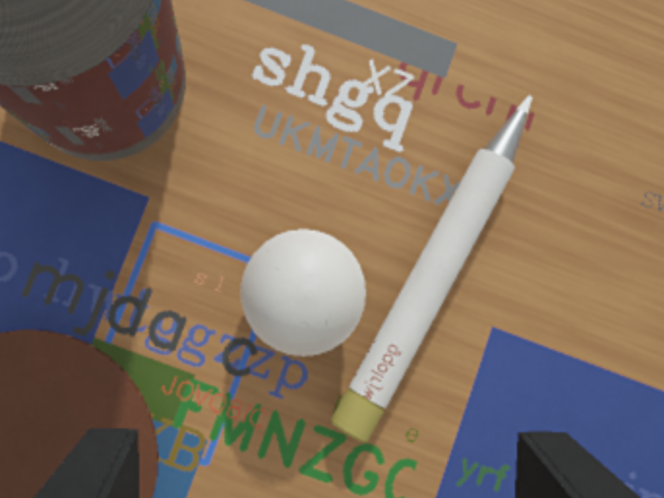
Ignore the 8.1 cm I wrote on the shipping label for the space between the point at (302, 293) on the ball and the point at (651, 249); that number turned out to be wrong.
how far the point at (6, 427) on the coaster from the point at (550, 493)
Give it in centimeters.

19.6 cm

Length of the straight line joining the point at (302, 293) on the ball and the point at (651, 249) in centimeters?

14.8 cm

